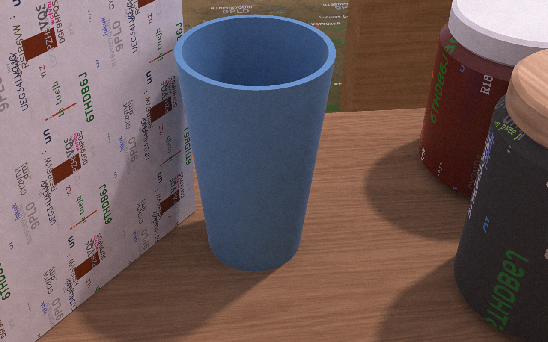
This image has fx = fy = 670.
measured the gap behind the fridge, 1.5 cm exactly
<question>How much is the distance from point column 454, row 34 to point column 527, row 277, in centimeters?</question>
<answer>Approximately 13.4 cm.</answer>
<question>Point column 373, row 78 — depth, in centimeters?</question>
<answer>Its depth is about 125 cm.</answer>
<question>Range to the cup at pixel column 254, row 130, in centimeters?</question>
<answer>Somewhere near 26.8 cm.</answer>
